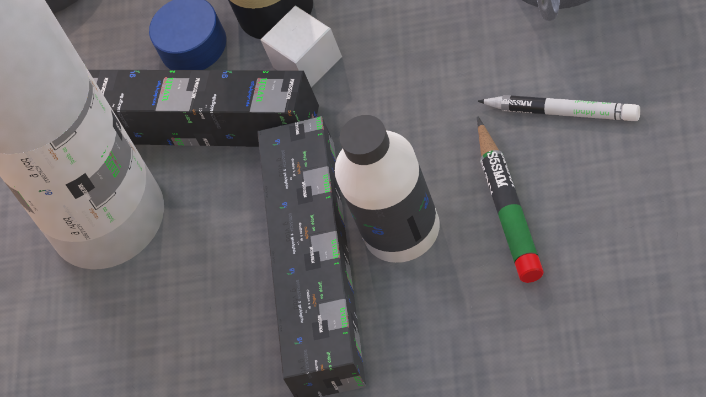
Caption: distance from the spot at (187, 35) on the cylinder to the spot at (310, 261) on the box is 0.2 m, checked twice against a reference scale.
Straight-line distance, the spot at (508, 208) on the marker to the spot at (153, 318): 0.22 m.
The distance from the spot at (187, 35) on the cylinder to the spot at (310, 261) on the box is 0.2 m.
